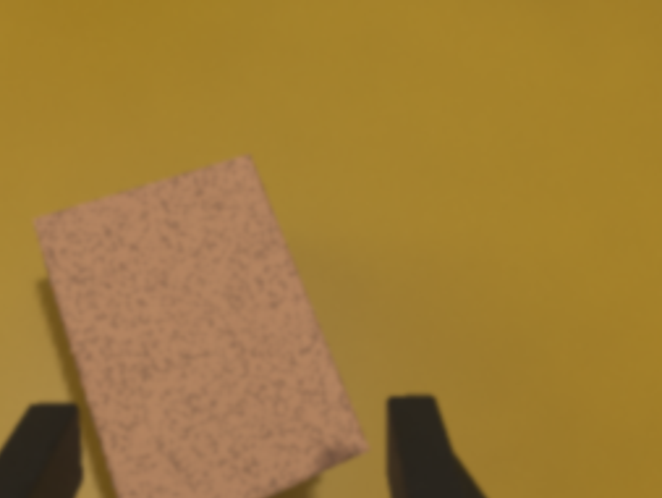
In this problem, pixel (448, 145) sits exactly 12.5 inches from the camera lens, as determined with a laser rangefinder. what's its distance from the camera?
The depth of pixel (448, 145) is 12.5 inches.
